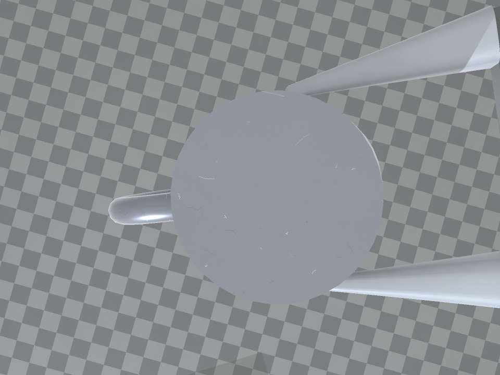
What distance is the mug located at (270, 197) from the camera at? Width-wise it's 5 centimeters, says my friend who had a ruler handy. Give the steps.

Physical size ≈ 5.0 cm (your figure)
Edges: (186, 140), (367, 253)
Size in the image = √((367 − 186)² + (253 − 140)²) = 213 px
Focal length ≈ 810 px
Distance from the camera = focal length × physical size / size in the image = 810 × 5.0 / 213 = 19.0 cm
